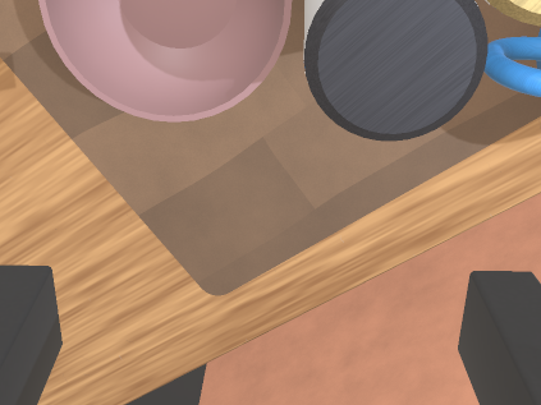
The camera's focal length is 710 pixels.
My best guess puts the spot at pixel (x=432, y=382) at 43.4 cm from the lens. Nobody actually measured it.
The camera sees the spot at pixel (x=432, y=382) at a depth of 83.9 cm.
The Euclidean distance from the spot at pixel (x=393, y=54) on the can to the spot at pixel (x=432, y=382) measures 70.4 cm.
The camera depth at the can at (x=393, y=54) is 20.3 cm.
